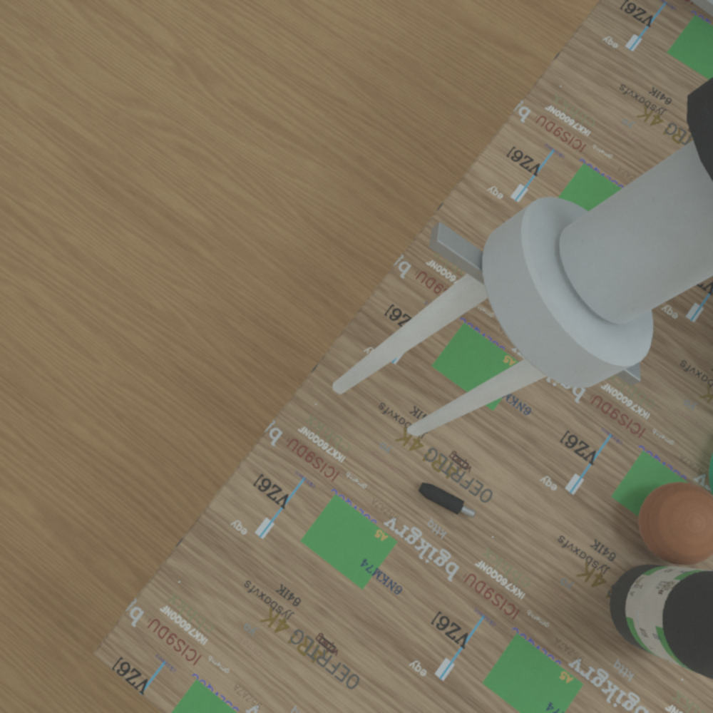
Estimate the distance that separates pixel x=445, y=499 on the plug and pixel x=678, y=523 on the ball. 15.8 cm
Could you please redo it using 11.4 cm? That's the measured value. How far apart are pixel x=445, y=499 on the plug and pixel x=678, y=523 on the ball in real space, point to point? 11.4 cm
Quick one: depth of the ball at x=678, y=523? 41.6 cm
